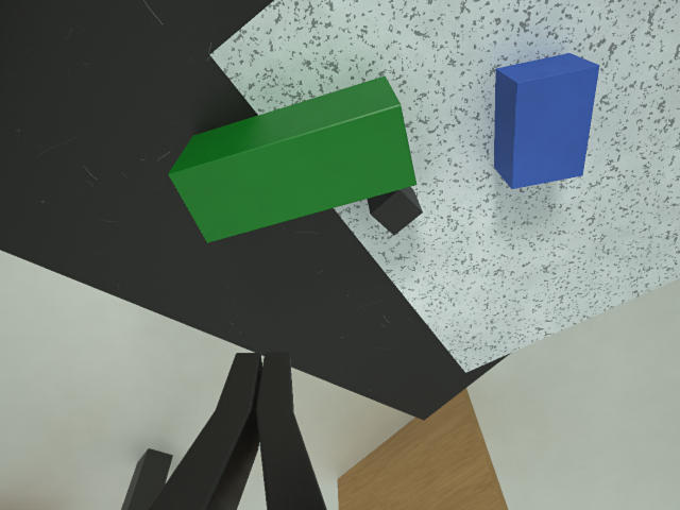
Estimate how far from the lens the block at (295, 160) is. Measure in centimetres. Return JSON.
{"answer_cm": 27.1}
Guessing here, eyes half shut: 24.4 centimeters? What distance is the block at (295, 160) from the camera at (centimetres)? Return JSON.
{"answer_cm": 27.1}
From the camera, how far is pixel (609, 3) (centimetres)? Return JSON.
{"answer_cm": 29.1}
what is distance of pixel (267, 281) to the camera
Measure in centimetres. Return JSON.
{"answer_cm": 41.6}
